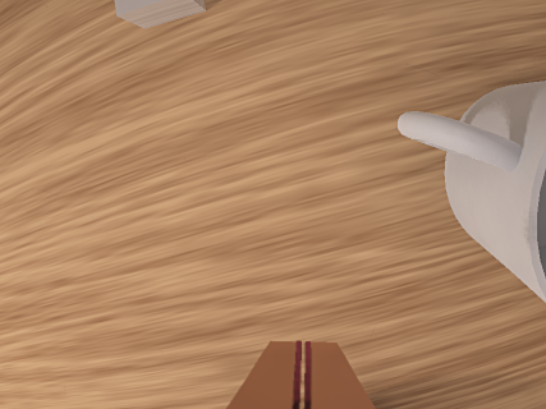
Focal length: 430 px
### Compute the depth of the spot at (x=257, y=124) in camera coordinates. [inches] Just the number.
8

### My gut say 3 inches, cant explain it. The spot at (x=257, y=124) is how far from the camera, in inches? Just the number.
8

